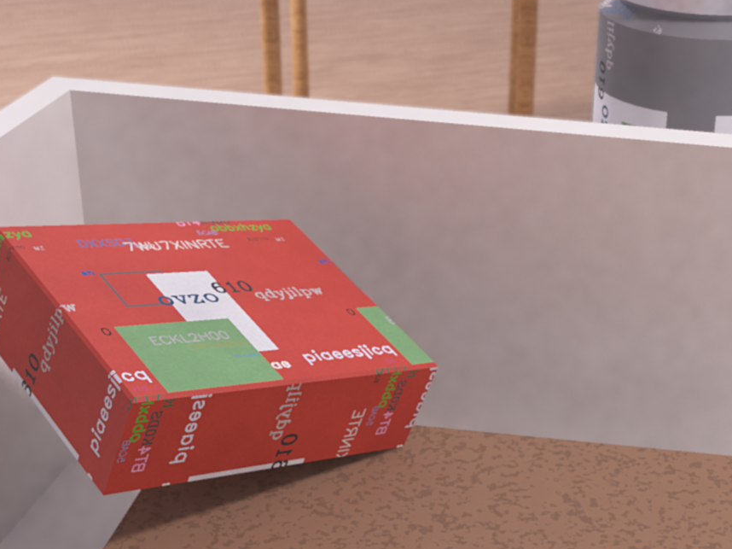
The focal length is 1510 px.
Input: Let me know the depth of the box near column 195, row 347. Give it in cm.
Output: 35.6cm.
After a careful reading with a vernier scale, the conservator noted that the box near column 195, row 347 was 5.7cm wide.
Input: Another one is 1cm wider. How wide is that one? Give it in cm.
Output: That would be 6.7cm.
